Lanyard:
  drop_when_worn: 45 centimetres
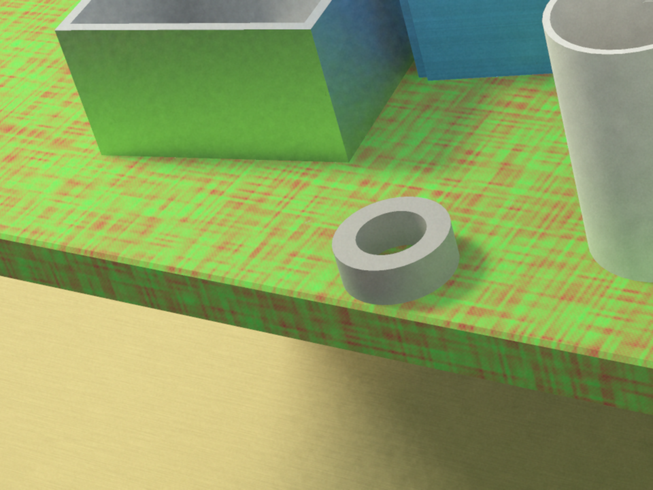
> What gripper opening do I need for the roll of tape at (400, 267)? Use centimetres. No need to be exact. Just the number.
5
